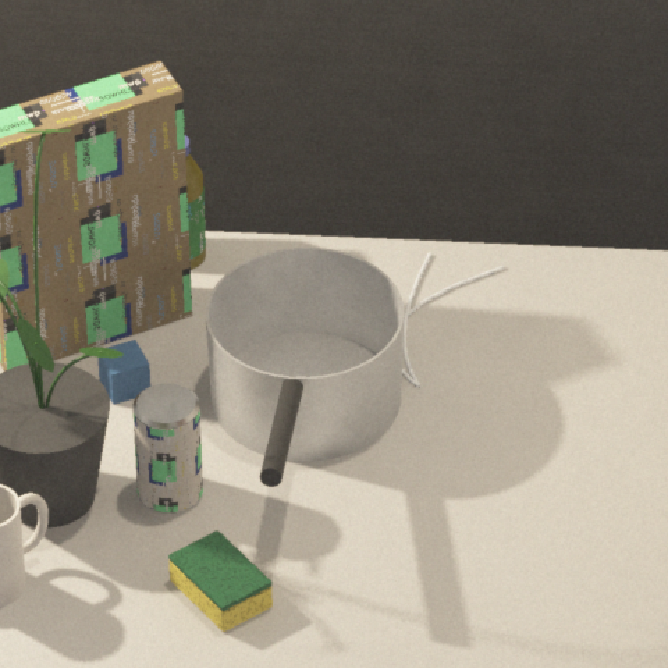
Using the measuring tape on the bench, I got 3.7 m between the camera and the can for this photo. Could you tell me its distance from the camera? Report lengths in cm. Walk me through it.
Depth ≈ 370.0 cm, as given
So the depth is 370.0 cm.
